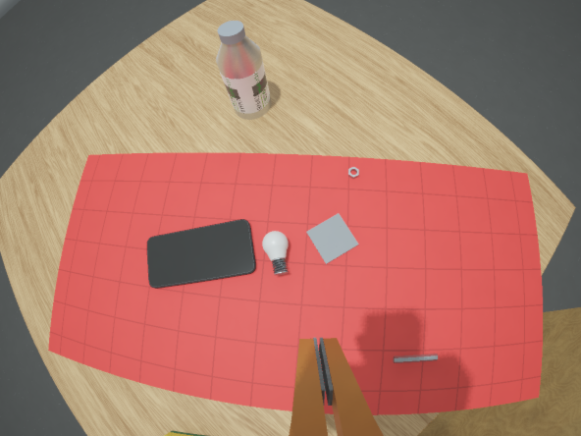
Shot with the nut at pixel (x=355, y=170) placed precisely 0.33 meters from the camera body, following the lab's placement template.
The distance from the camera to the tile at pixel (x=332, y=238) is 0.31 meters.
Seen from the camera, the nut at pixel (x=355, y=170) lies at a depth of 0.33 meters.
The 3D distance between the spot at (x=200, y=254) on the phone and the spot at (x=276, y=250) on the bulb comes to 0.08 meters.
